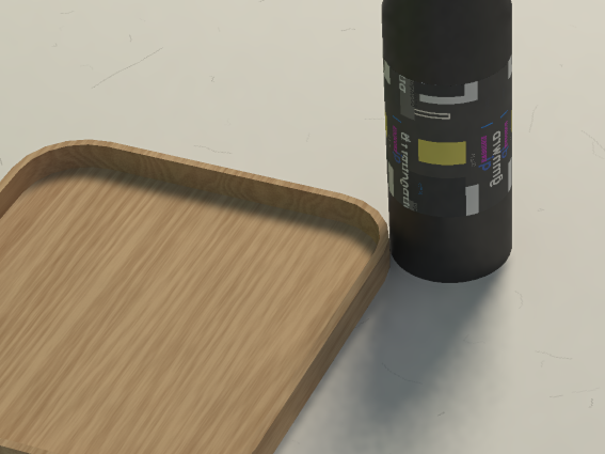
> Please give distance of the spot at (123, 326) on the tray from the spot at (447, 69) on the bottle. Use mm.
About 199 millimetres
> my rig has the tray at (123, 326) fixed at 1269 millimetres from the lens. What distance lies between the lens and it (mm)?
1269 millimetres
